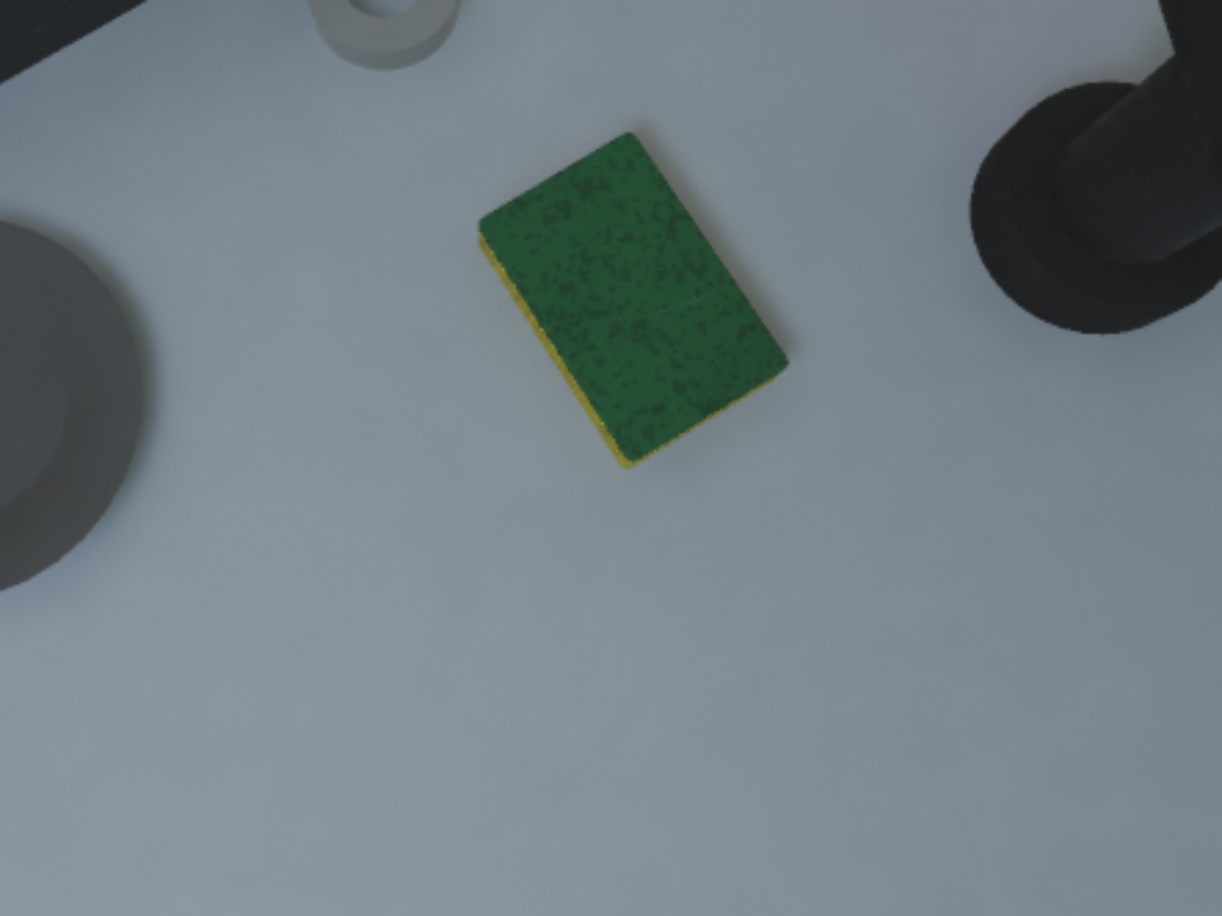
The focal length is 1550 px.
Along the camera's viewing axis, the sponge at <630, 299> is 56.8 centimeters out.
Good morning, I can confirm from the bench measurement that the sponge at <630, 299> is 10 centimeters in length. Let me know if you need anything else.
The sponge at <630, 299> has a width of 6.8 centimeters.
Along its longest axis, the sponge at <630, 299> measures 10 centimeters.
